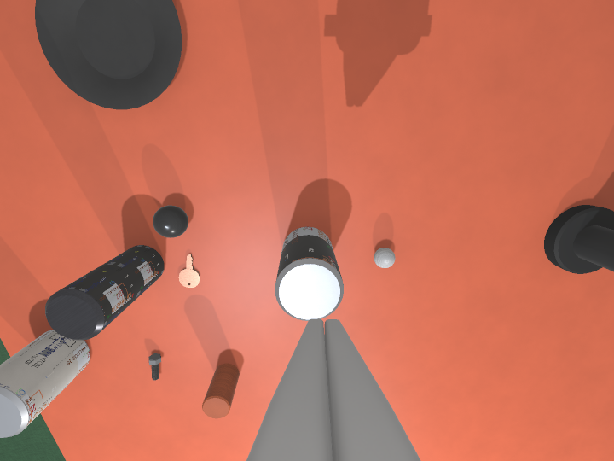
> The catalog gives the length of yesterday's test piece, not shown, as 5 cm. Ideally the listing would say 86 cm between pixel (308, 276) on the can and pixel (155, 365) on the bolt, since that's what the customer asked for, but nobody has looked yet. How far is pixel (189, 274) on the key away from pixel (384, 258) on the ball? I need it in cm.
The straight-line distance between pixel (189, 274) on the key and pixel (384, 258) on the ball is 26 cm.
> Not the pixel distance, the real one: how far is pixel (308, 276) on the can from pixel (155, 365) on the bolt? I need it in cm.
The direct distance between pixel (308, 276) on the can and pixel (155, 365) on the bolt works out to 31 cm.
